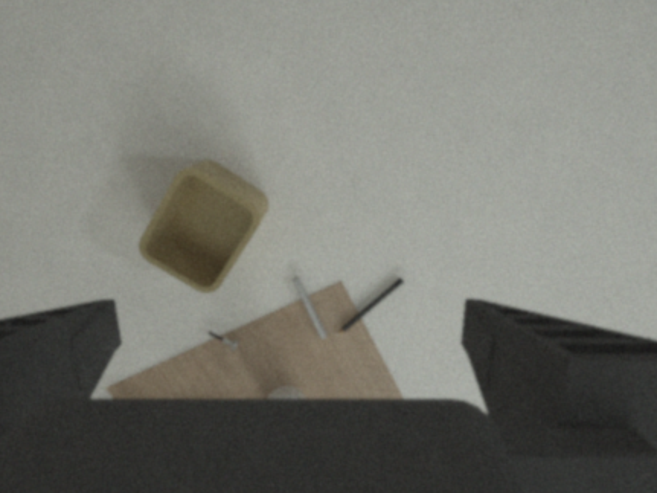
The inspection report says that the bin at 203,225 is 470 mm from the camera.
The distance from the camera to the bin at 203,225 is 470 mm.
